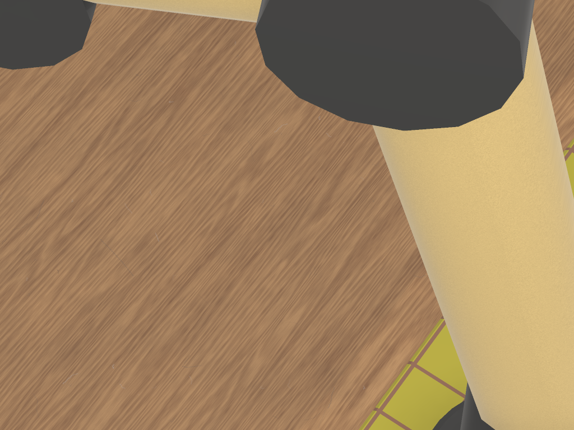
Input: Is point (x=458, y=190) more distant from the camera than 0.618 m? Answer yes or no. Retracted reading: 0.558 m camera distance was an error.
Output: Yes.
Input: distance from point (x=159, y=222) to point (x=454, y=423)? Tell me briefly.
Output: Roughly 0.939 m.
